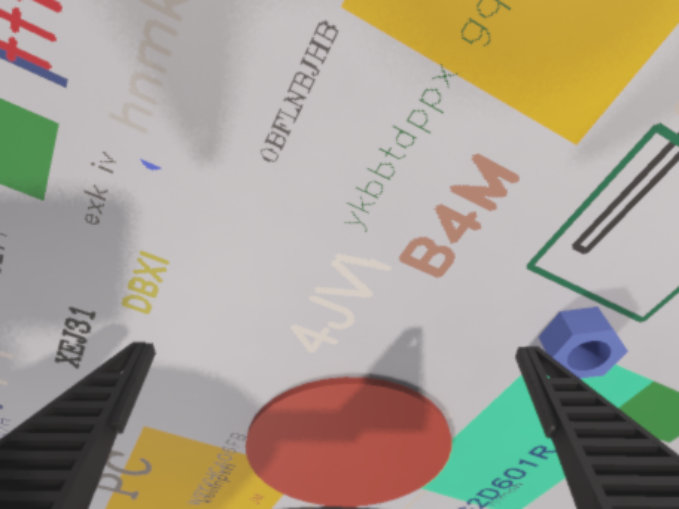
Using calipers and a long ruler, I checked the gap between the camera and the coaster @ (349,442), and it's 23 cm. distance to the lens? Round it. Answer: 23 cm from the camera.
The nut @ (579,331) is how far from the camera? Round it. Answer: 18 cm from the camera.
